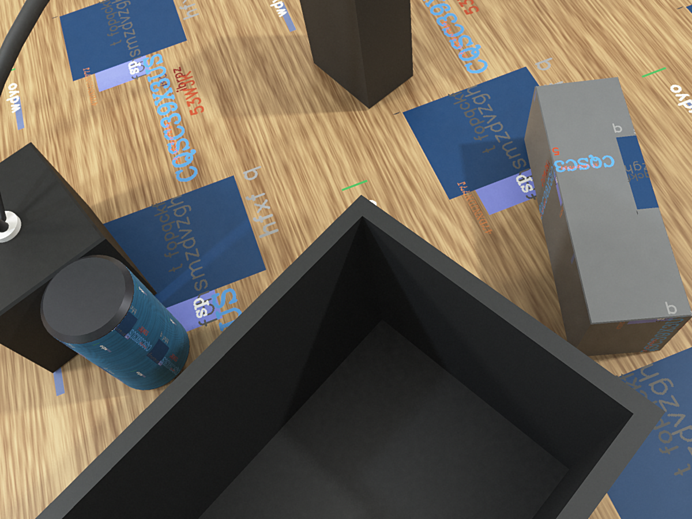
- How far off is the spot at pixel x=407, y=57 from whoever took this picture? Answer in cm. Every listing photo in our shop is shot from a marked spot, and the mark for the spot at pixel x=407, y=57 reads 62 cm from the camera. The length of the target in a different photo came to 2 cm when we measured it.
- 62 cm
